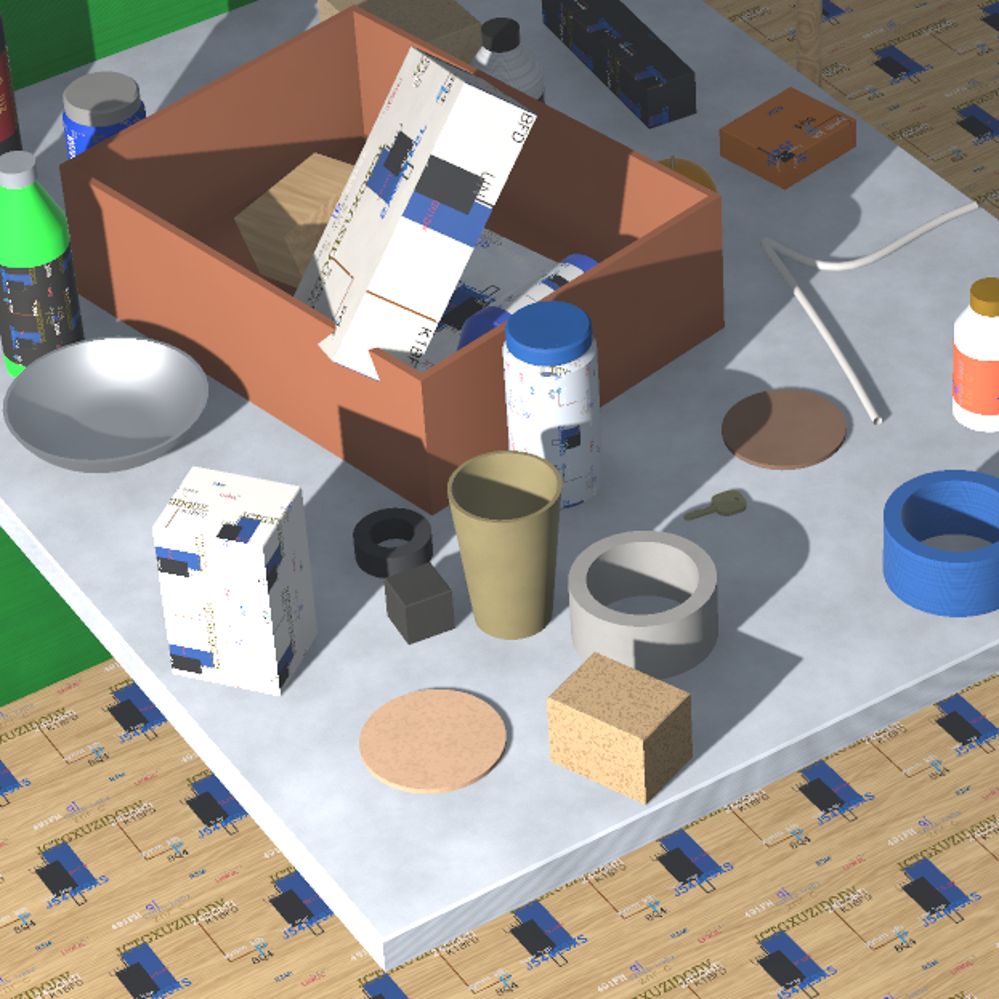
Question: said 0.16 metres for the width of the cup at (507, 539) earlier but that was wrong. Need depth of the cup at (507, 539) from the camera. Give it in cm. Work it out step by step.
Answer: Actual size ≈ 6.5 cm
Opposite edges: (459, 545), (557, 545)
Apparent size = 557 − 459 = 98 px
Focal length ≈ 3900 px
Distance = focal length × actual size / apparent size = 3900 × 6.5 / 98 = 258.7 cm
